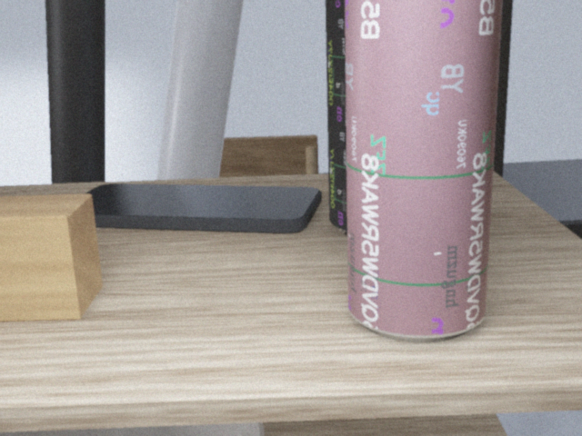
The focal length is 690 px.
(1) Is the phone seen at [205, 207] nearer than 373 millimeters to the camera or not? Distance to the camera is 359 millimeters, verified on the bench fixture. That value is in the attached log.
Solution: yep
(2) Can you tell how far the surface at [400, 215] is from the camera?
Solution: 210 millimeters
